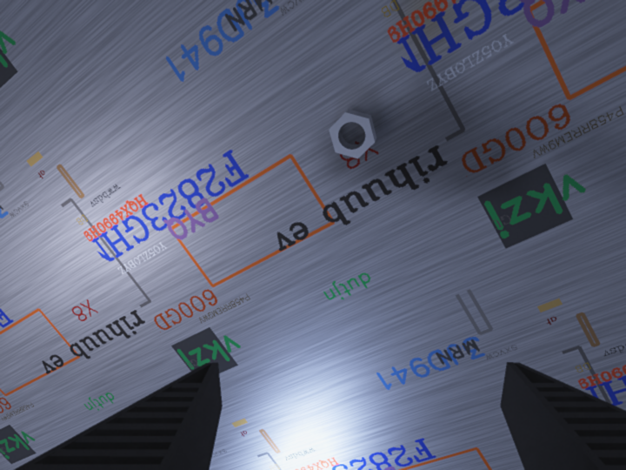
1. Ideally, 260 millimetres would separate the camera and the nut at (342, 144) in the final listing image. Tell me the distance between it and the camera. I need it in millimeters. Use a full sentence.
The nut at (342, 144) has a depth from the camera of 195 millimetres.
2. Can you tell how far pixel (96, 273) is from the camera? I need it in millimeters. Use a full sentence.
Pixel (96, 273) is at a depth of 253 millimetres.
